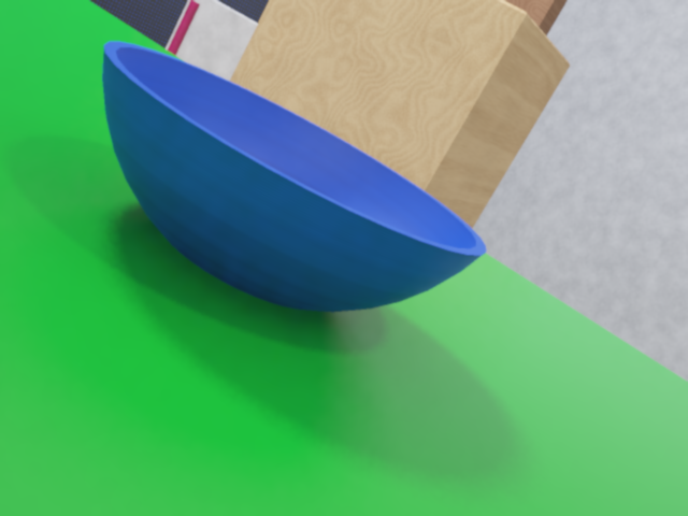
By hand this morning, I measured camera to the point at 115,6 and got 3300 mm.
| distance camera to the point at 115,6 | 3300 mm. |
